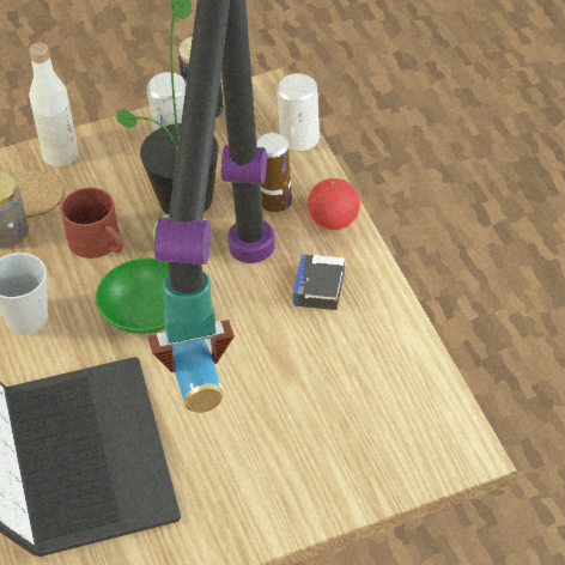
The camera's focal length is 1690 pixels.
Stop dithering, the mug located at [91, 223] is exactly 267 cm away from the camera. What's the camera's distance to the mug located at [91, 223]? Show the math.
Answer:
Depth ≈ 267.0 cm (as stated)
There's nothing to calculate: the depth is 267.0 cm.
